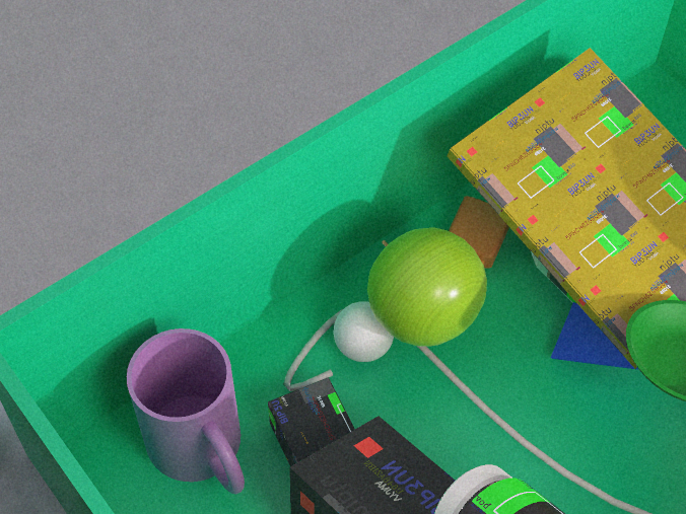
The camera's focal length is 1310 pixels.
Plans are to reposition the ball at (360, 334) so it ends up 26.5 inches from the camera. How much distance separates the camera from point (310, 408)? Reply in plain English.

Maybe 34.5 inches.

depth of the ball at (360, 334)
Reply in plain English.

The depth is 35.6 inches.

